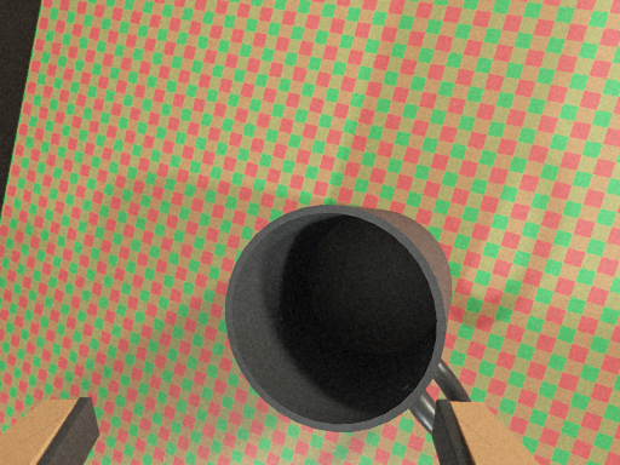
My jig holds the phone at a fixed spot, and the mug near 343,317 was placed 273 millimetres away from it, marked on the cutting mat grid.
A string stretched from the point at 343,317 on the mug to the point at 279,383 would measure 84 millimetres.
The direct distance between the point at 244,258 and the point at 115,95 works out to 201 millimetres.
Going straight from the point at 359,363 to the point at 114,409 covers 188 millimetres.
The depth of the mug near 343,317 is 273 millimetres.
